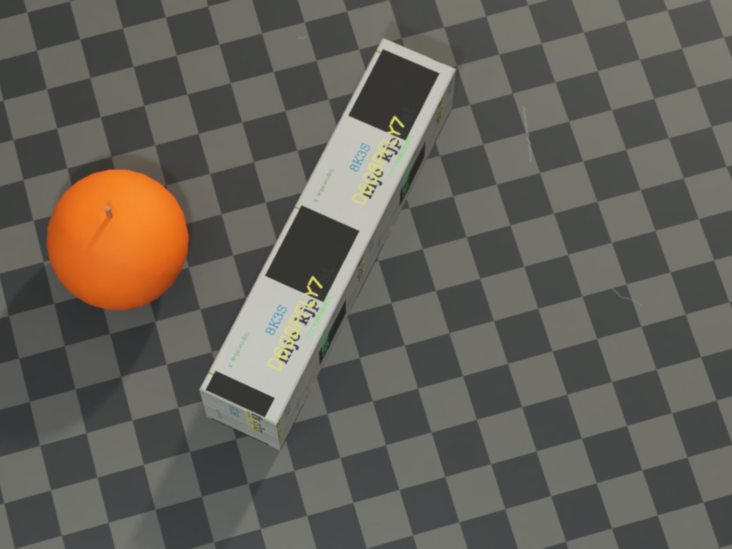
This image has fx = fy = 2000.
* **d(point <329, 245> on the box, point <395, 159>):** 5 cm.
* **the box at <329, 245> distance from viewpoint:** 89 cm.
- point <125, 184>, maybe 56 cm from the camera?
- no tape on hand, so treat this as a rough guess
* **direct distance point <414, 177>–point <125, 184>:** 14 cm.
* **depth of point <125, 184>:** 89 cm.
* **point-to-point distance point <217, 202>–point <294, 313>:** 9 cm.
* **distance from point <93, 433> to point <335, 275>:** 13 cm.
